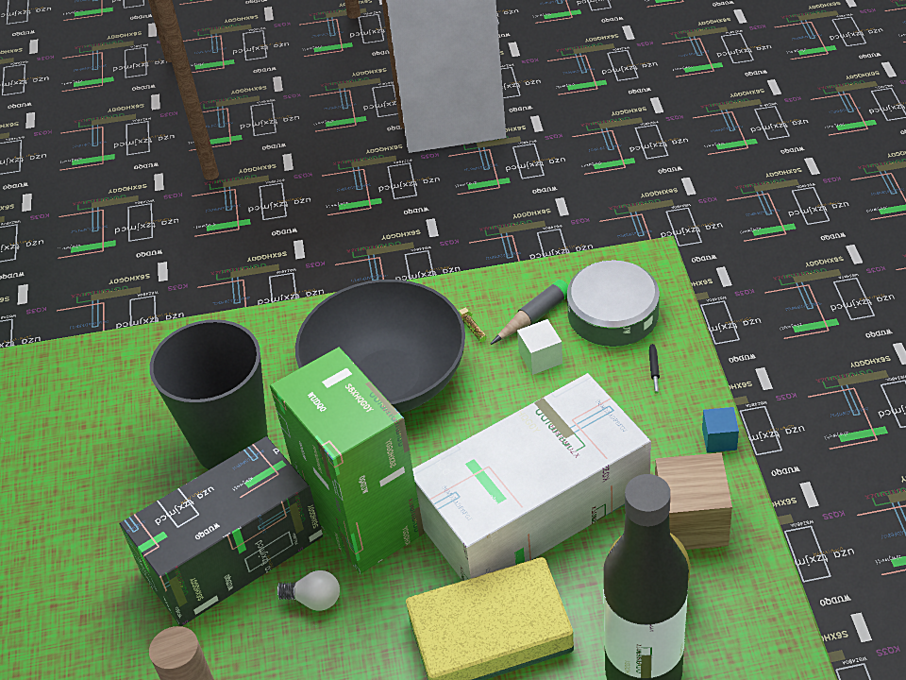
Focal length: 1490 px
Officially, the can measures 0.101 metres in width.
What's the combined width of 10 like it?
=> 1.01 metres.
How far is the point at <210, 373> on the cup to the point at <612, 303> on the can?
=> 0.44 metres.
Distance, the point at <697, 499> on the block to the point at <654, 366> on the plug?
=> 0.23 metres.
